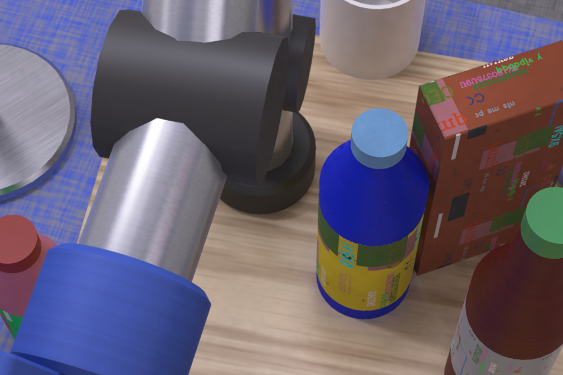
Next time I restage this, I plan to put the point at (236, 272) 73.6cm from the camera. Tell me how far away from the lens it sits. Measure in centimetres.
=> 84.2cm
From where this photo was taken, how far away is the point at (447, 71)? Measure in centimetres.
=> 91.4cm
